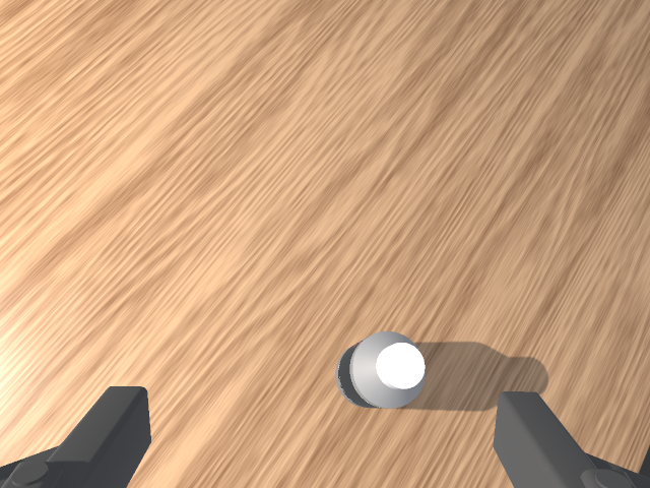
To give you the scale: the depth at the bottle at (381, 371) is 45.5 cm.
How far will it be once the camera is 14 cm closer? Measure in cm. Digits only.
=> 31.5
